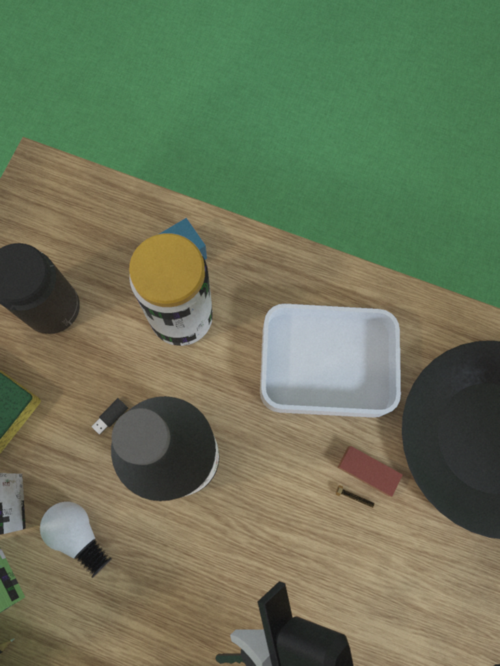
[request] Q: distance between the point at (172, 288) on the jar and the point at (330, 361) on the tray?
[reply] roughly 22 cm
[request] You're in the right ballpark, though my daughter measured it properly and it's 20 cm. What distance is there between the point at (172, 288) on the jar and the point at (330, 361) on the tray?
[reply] 20 cm
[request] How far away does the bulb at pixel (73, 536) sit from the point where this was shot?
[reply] roughly 50.1 cm
